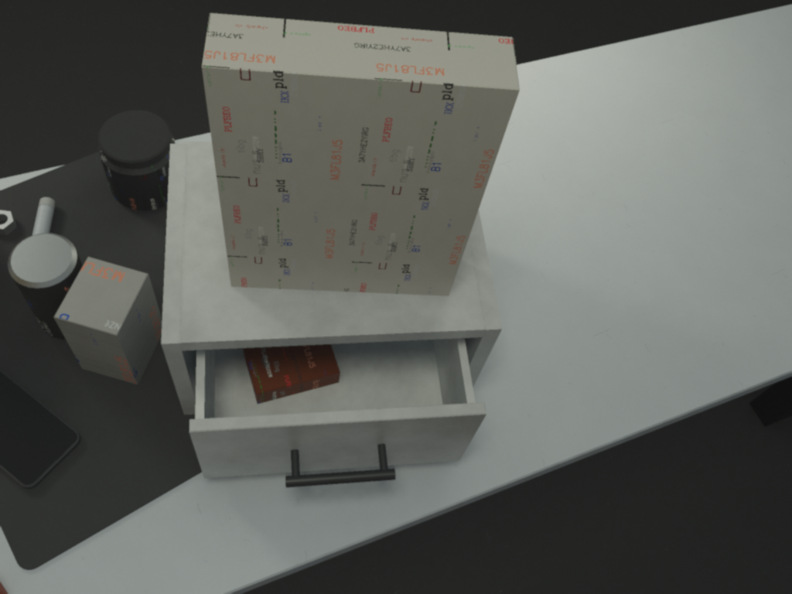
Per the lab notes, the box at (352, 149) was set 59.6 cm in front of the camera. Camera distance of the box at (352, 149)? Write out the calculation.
Distance from the camera = 59.6 cm (as stated)
Answer: 59.6 cm
